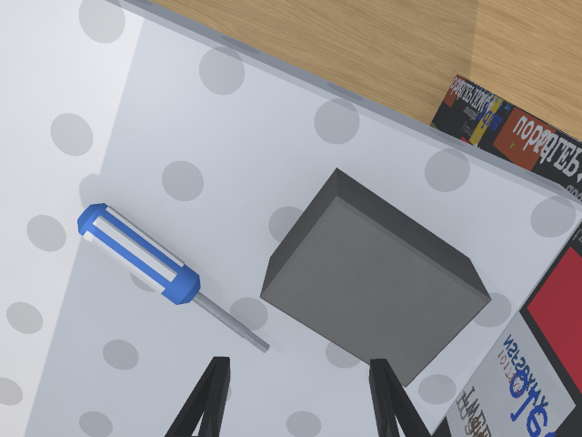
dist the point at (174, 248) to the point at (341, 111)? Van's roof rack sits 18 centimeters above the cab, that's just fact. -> 8 centimeters.
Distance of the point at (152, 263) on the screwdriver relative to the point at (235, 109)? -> 6 centimeters.
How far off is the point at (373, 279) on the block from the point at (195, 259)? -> 7 centimeters.
